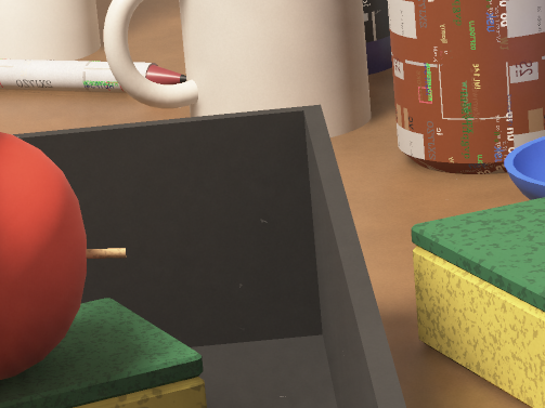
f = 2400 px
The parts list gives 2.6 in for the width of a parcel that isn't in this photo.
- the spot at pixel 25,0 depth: 46.1 in
